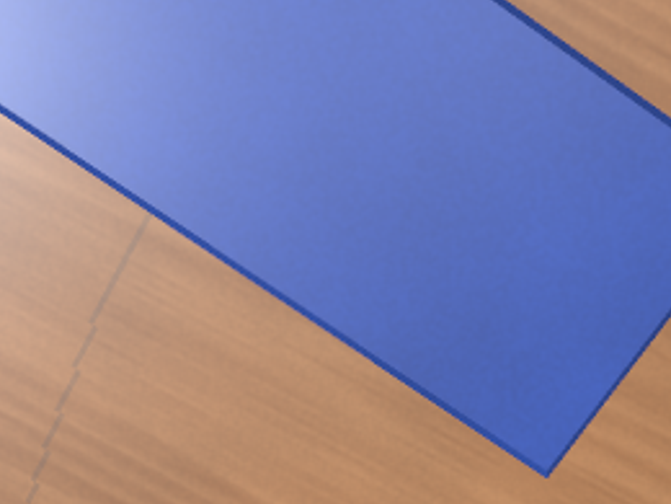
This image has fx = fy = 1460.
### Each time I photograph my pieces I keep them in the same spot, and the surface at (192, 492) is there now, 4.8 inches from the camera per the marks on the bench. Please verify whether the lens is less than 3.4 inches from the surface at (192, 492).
no

